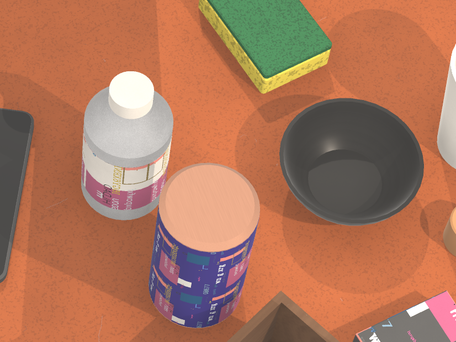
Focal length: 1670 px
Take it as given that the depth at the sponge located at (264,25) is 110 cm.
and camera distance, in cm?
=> 110 cm
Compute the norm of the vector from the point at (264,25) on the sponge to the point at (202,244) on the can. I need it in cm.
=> Around 22.9 cm
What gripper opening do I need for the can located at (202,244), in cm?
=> Around 5.5 cm
